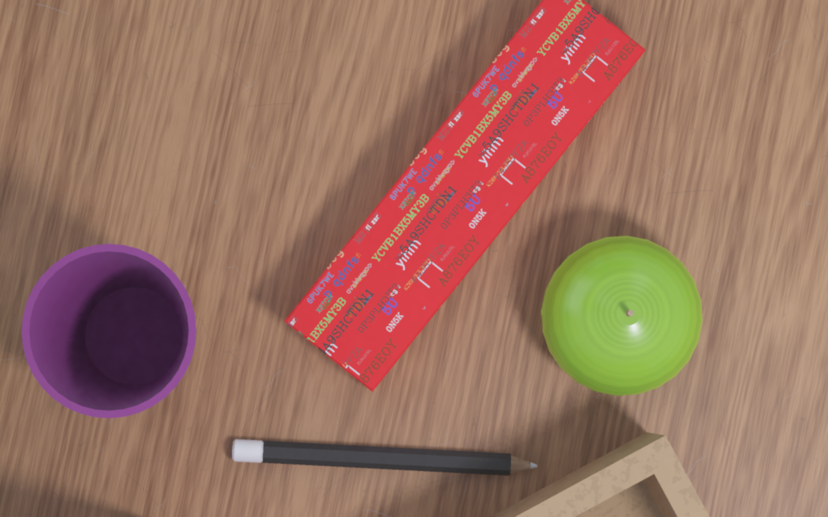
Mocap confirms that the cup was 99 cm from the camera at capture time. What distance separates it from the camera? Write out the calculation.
Distance from the camera ≈ 99.0 cm (given)
There's nothing to calculate: the depth is 99.0 cm.
